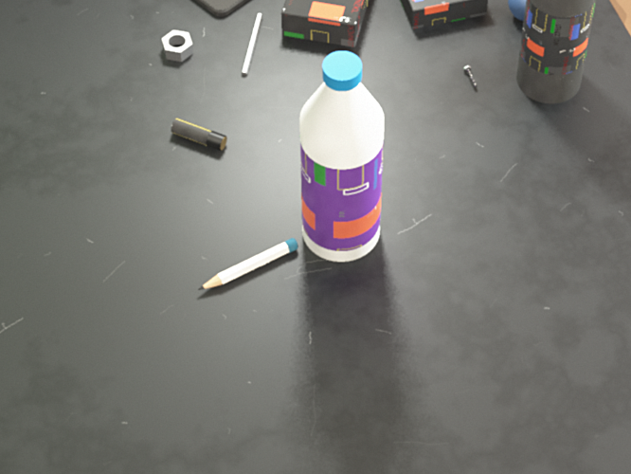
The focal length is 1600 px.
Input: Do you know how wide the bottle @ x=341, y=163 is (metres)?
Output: 0.06
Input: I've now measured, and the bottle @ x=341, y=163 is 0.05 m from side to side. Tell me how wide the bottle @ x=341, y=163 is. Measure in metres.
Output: 0.05
